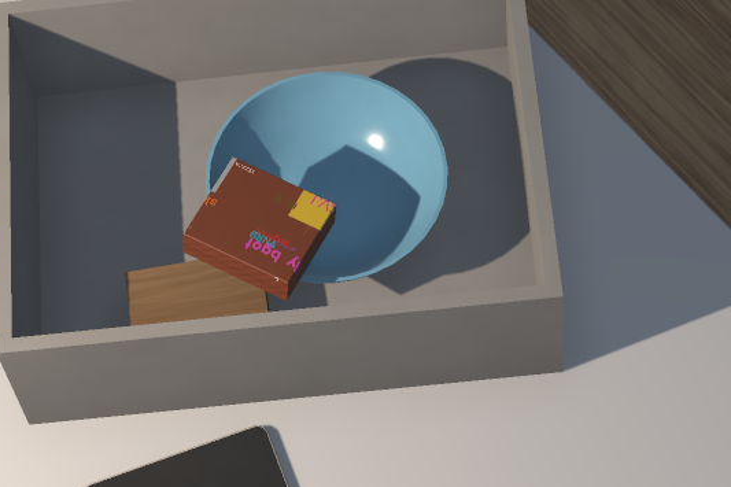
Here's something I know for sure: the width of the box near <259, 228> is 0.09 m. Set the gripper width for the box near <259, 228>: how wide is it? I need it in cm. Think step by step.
Physical size = 9.0 cm, as given
Answer: 9.0 cm
